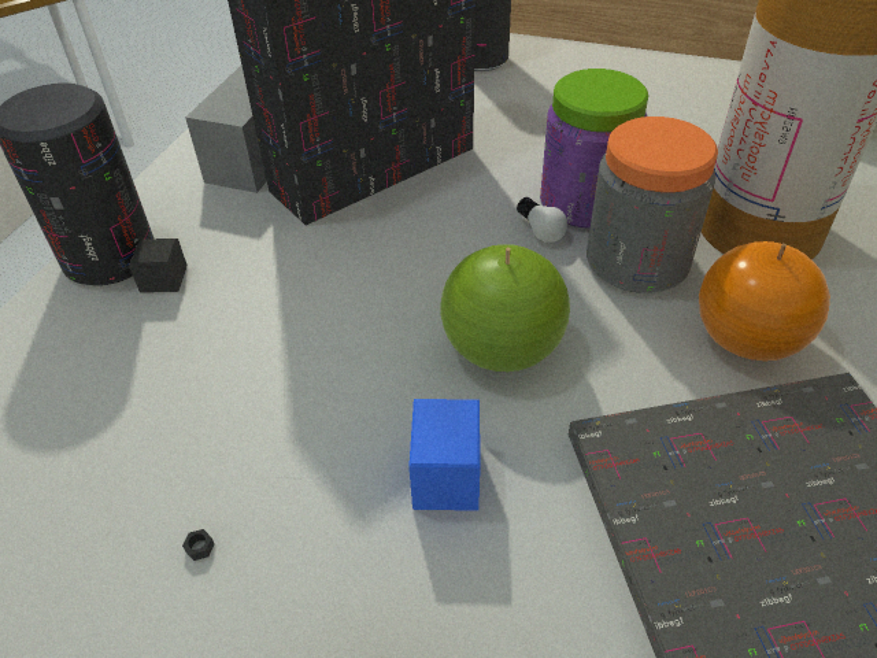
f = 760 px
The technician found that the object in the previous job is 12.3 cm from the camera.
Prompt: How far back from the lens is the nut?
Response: approx. 39.1 cm

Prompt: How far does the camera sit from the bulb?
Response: approx. 54 cm

